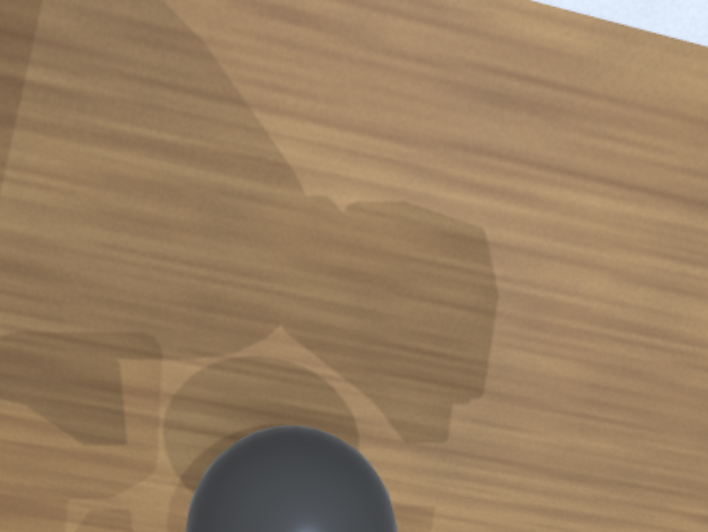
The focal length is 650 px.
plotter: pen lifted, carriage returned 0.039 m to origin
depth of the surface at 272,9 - 0.108 m
